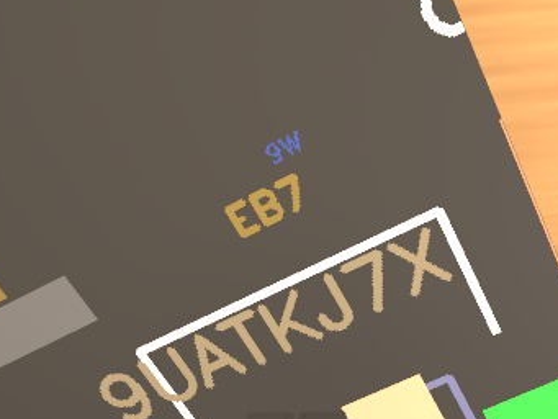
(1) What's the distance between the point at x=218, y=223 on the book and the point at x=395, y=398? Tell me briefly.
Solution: Roughly 54 mm.
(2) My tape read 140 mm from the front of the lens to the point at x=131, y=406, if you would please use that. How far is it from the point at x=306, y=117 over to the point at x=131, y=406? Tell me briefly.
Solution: 72 mm
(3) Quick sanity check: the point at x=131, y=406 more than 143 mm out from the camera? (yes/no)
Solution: No.
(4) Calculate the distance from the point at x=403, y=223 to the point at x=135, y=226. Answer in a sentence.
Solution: It comes to 50 mm.
